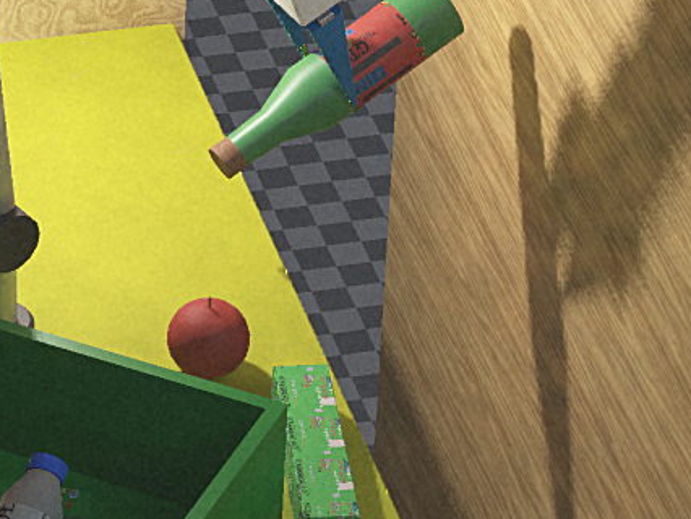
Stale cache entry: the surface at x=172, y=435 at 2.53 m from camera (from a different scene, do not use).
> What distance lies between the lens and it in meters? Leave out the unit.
3.89
